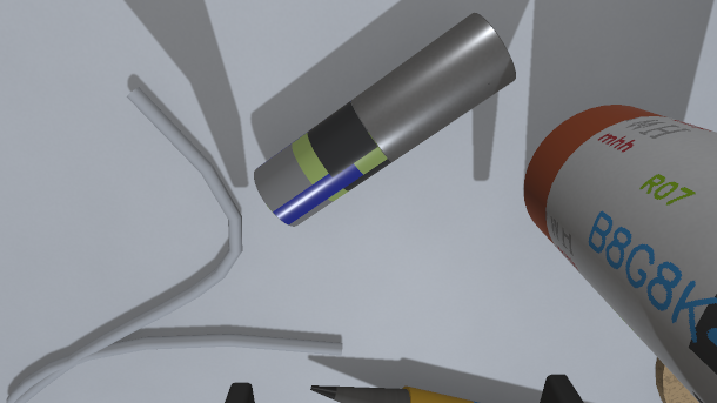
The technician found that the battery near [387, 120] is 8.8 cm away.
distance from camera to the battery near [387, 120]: 8.8 cm
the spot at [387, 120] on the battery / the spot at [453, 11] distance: 3.1 cm
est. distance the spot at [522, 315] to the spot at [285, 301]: 7.2 cm
